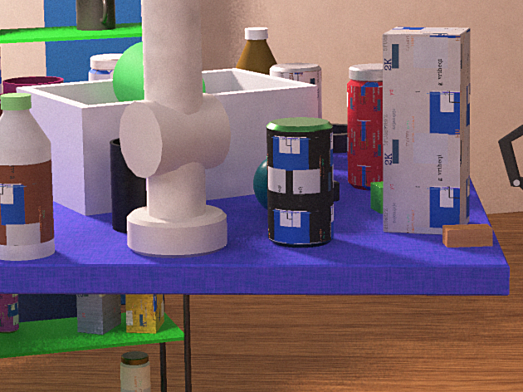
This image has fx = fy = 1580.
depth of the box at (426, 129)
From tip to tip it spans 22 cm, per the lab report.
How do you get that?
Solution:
Physical size ≈ 22.0 cm (from the question)
Edge pixels: (426, 27), (426, 233)
Size in the image = 233 - 27 = 206 px
Distance from the camera = focal length · physical size / size in the image = 1580 · 22.0 / 206 = 168.7 cm
